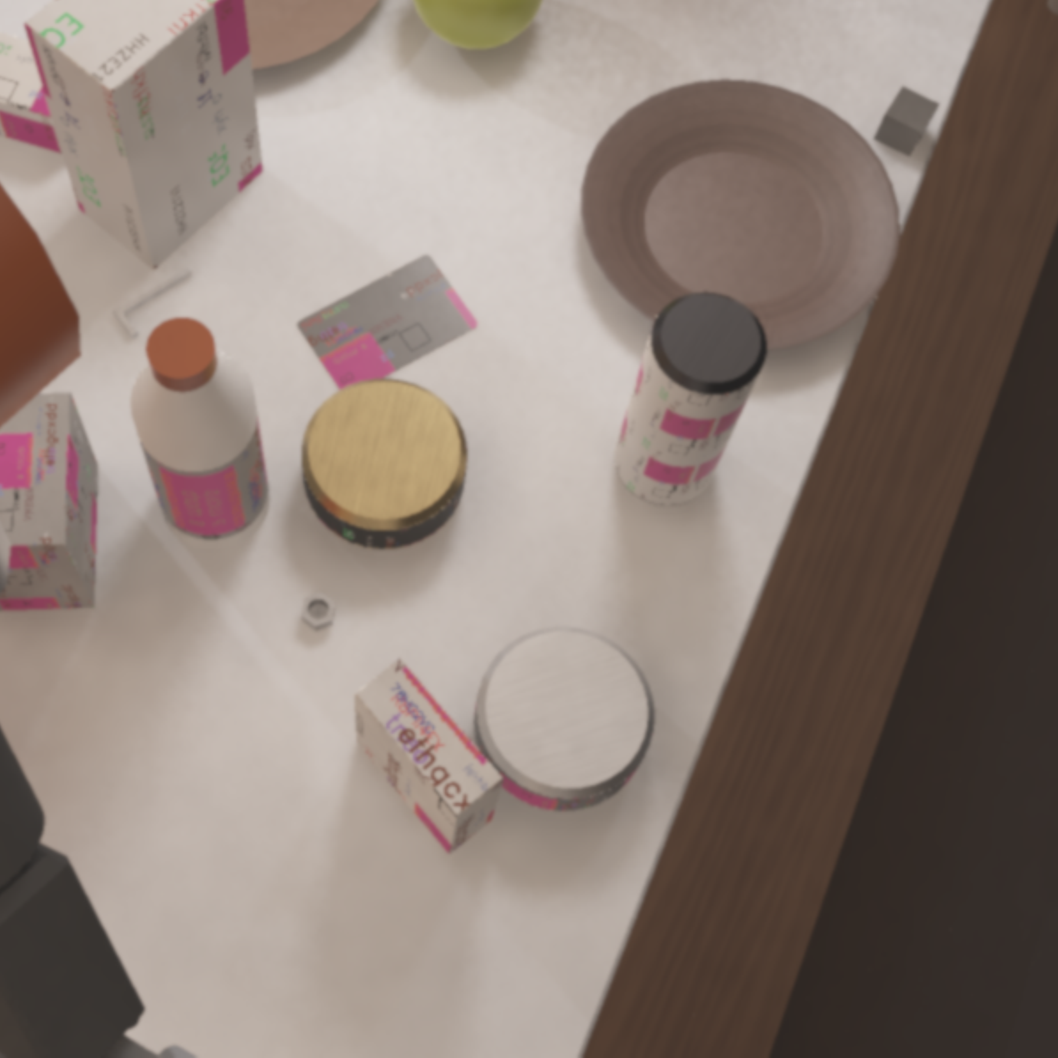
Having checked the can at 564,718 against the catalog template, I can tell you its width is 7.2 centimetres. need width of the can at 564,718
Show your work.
Physical size = 7.2 cm (given)
Answer: 7.2 cm
